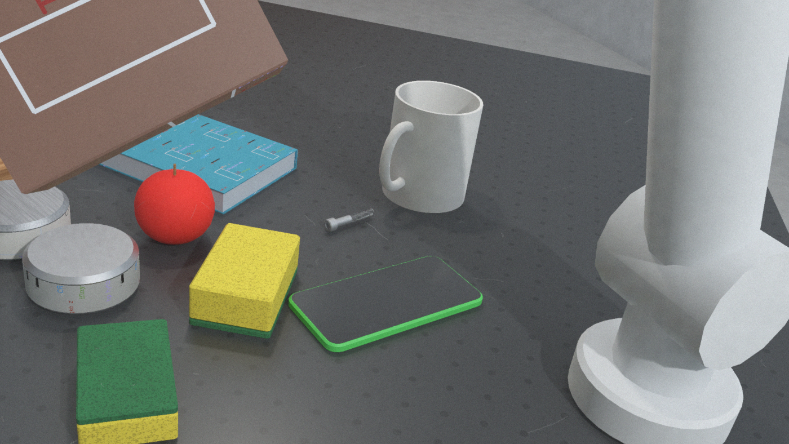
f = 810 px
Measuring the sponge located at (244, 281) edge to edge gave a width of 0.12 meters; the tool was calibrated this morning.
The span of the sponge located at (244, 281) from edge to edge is 0.12 meters.
